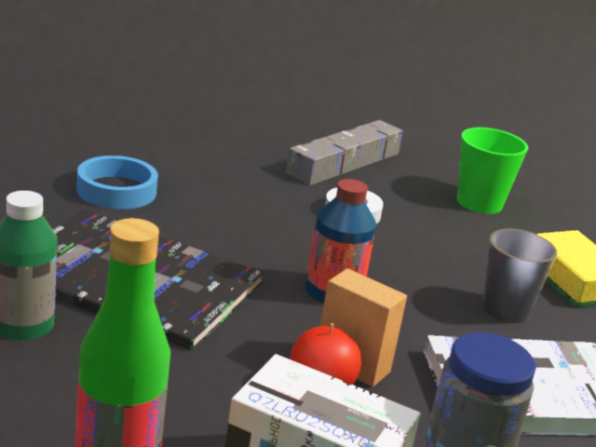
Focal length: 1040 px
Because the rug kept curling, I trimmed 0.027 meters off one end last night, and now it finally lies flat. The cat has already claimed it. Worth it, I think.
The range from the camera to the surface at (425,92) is 1.675 meters.
